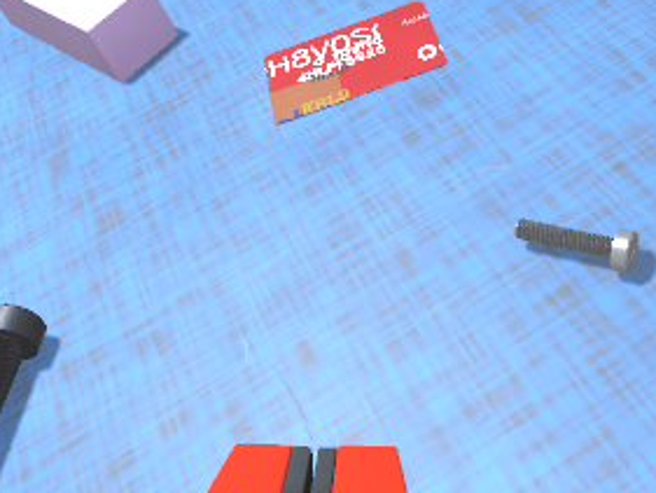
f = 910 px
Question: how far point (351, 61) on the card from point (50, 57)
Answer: Roughly 19.4 cm

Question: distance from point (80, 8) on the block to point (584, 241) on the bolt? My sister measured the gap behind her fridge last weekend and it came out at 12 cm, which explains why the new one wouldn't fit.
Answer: Roughly 29.7 cm

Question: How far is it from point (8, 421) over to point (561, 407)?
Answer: Roughly 21.3 cm

